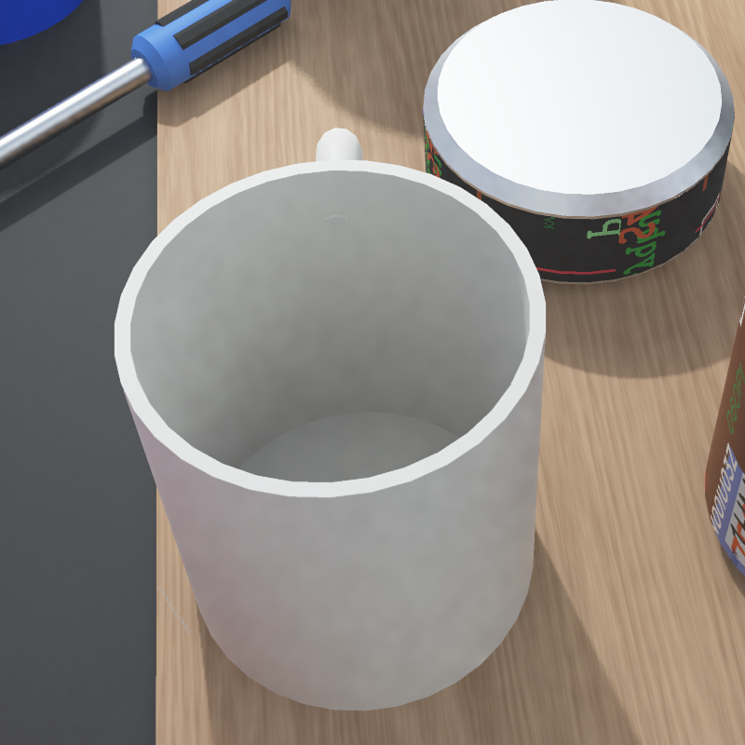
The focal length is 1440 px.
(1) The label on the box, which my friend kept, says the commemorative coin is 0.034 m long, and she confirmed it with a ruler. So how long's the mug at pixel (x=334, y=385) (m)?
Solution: 0.12
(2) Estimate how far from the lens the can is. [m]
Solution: 0.38
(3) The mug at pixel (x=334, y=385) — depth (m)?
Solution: 0.354
